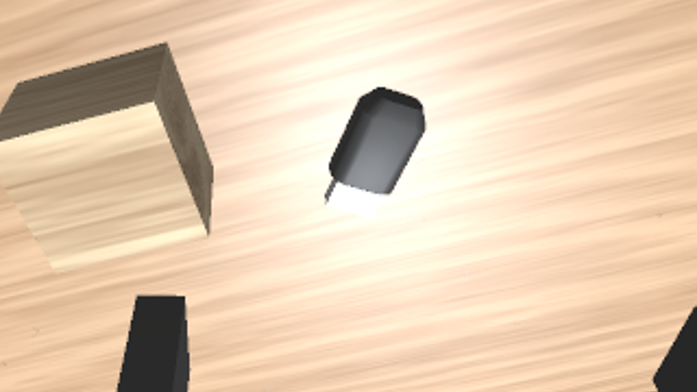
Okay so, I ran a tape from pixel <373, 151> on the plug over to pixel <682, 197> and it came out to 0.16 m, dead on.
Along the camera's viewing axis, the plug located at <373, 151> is 0.3 m out.
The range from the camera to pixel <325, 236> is 0.34 m.
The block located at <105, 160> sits 0.25 m from the camera.
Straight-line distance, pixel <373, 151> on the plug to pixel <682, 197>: 0.16 m.
